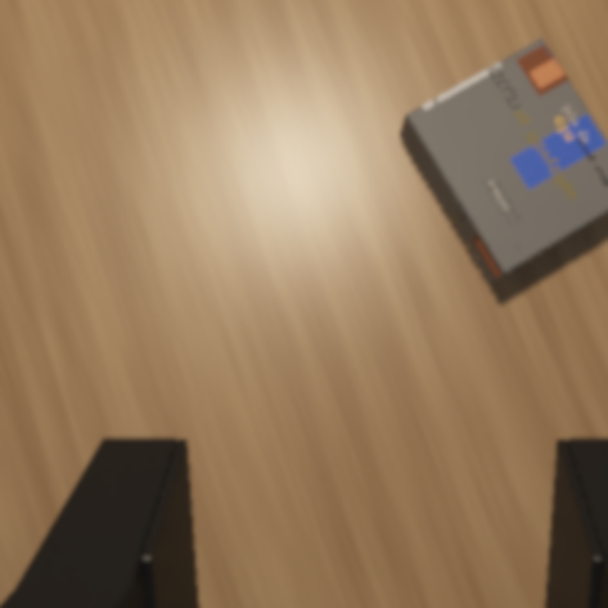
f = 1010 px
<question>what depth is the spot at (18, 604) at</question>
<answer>9.2 centimetres.</answer>
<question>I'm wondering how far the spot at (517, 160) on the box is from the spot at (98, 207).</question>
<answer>15.6 centimetres.</answer>
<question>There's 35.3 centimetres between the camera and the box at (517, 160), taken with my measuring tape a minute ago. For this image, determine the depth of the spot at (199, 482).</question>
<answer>37.5 centimetres.</answer>
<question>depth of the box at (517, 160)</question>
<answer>35.3 centimetres.</answer>
